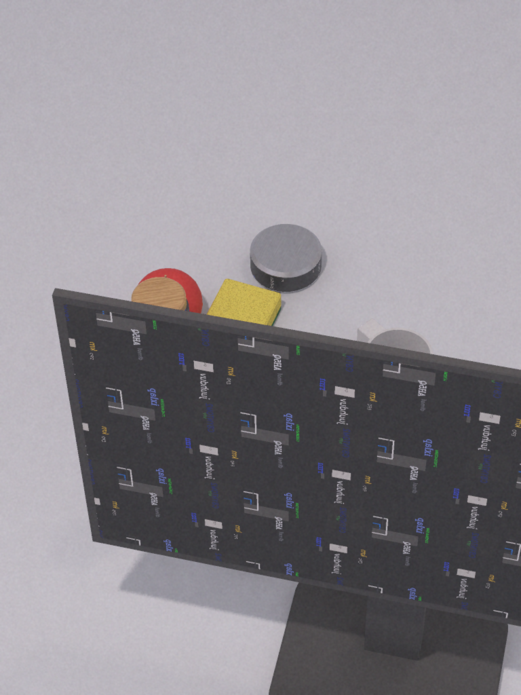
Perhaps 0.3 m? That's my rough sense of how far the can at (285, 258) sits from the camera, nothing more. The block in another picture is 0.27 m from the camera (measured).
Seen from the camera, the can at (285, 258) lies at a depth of 2 m.
